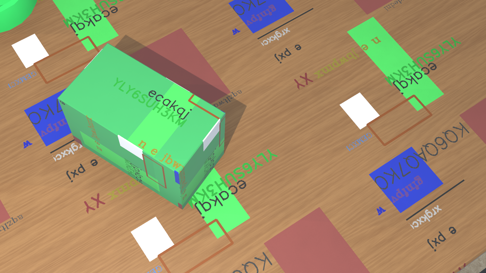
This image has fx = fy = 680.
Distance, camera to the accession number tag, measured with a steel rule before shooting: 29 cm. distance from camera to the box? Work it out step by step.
Physical size ≈ 14.1 cm
Endpoints: (75, 78), (213, 167)
Size in the image = √((213 − 75)² + (167 − 78)²) = 164 px
Distance = focal length × physical size / size in the image = 680 × 14.1 / 164 = 58.5 cm
